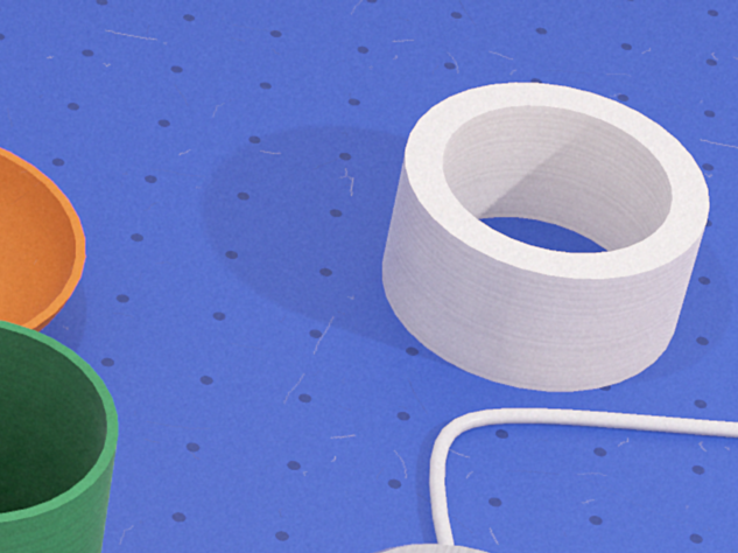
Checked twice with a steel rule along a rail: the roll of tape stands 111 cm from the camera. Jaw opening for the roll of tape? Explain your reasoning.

Distance = 111.0 cm (your figure)
Edge pixels: (395, 200), (689, 274)
Size in pixels = √((689 − 395)² + (274 − 200)²) = 303 px
Focal length ≈ 3300 px
Real size = distance × size in pixels ÷ focal length = 111.0 × 303 ÷ 3300 = 10.2 cm
